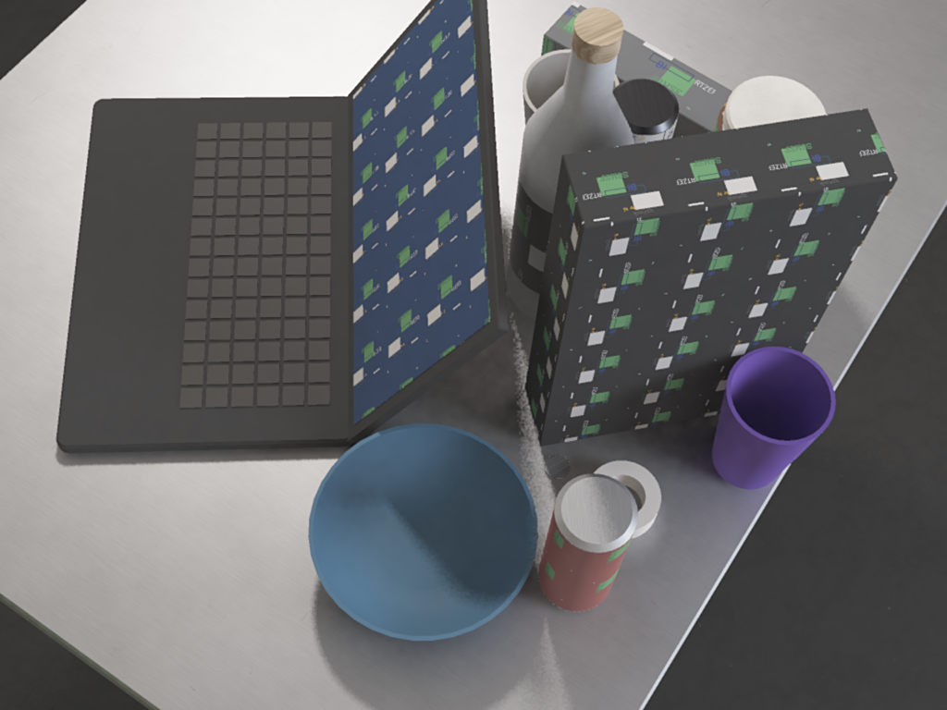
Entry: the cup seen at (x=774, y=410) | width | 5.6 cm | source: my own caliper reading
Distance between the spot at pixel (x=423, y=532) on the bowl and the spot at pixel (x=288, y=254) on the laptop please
20.2 cm.
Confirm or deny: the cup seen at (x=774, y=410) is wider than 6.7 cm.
No.
